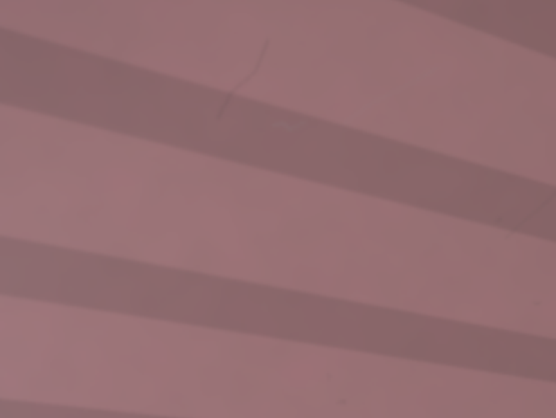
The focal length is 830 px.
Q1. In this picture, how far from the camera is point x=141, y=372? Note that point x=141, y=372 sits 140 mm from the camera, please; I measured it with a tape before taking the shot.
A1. 140 mm

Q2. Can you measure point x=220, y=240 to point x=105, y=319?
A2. roughly 22 mm

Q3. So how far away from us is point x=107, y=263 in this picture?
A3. roughly 127 mm

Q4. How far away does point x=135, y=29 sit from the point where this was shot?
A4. roughly 110 mm

